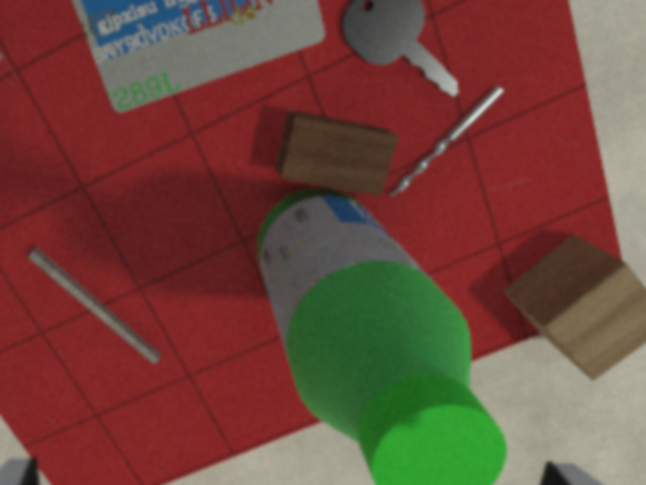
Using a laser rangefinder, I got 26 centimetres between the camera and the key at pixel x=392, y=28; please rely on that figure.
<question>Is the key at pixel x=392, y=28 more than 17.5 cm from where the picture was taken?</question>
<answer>yes</answer>
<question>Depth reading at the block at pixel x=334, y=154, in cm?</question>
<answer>~25.4 cm</answer>
